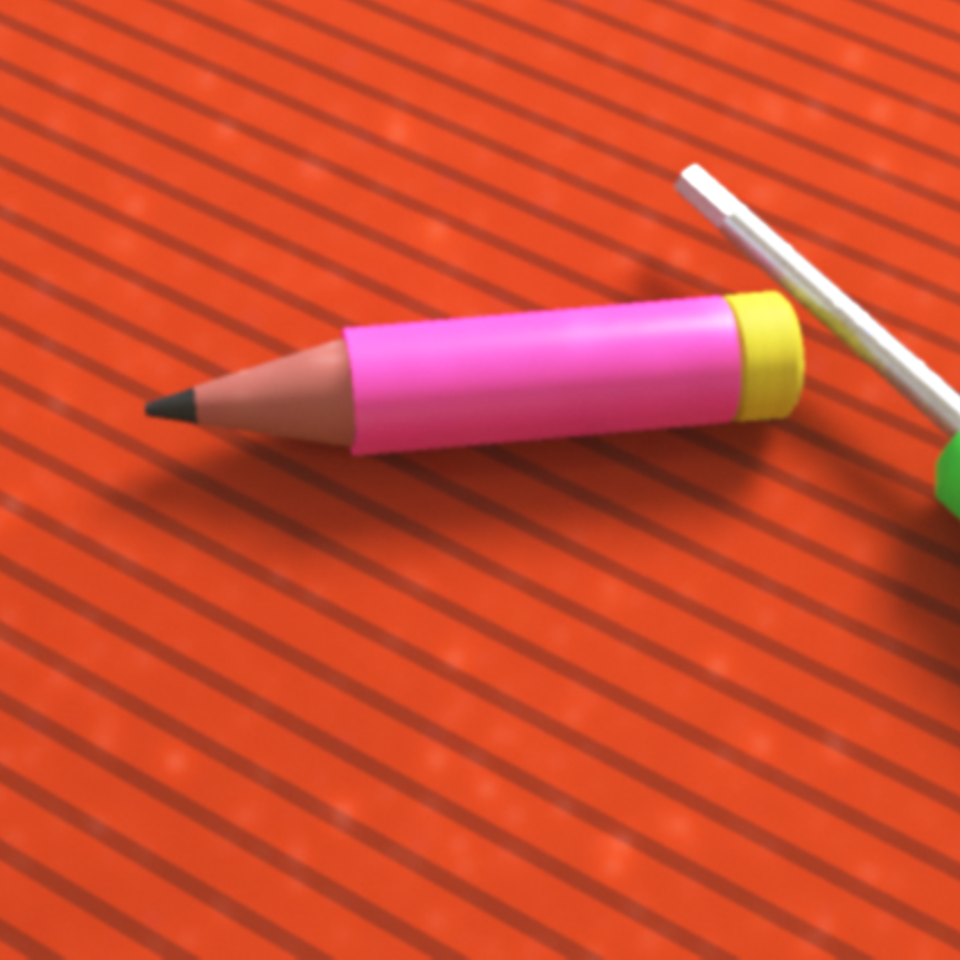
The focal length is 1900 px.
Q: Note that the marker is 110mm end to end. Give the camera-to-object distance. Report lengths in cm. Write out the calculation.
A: Actual size = 11.0 cm (given)
Edges: (145, 410), (802, 352)
Size in pixels = sqrt((802 - 145)^2 + (410 - 352)^2) = 660 px
Distance = focal length * actual size / size in pixels = 1900 * 11.0 / 660 = 31.7 cm
